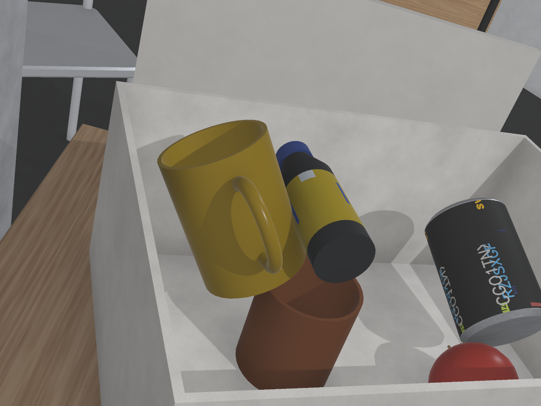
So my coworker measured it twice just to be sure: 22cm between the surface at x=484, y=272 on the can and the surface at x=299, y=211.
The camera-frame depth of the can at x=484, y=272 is 69.1cm.
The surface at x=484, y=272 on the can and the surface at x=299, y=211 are 22cm apart.
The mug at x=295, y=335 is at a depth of 62.4cm.
